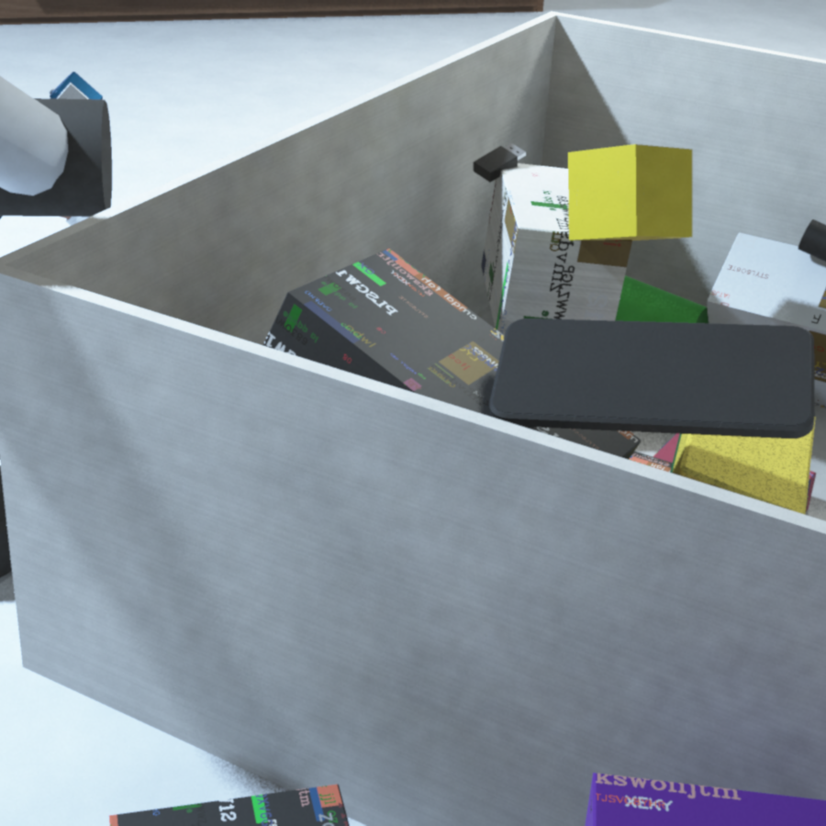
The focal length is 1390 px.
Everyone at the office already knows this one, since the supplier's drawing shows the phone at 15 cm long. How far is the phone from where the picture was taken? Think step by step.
Actual span = 15.0 cm (from the question)
Edges: (497, 368), (813, 383)
Span in the image = sqrt((813 - 497)^2 + (383 - 368)^2) = 316 px
Distance from the camera = focal length * actual span / span in the image = 1390 * 15.0 / 316 = 66.0 cm
